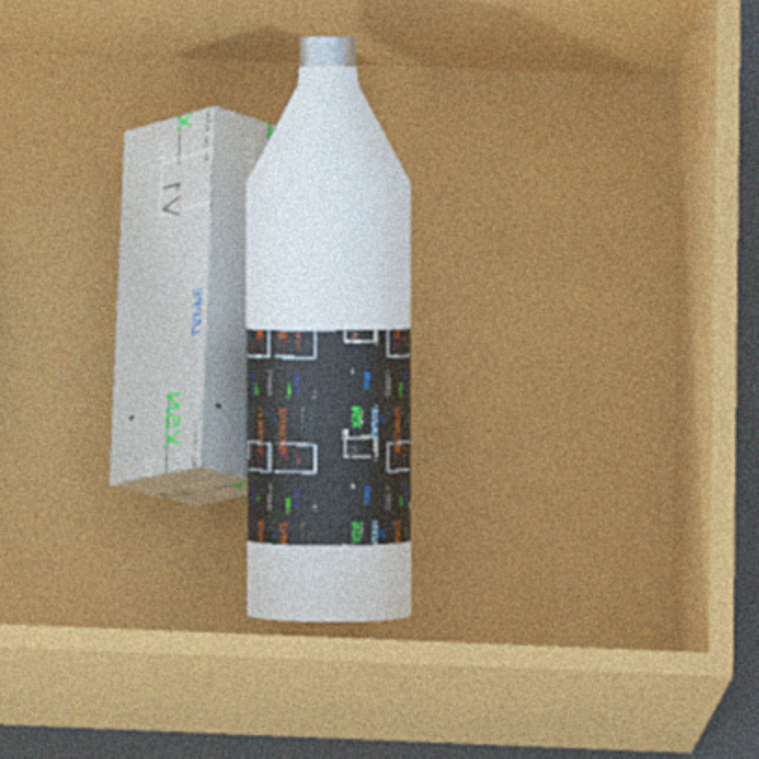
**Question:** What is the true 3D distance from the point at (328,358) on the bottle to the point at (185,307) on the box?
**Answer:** Around 0.11 m.

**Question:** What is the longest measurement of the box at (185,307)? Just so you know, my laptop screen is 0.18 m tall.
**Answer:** close to 0.22 m

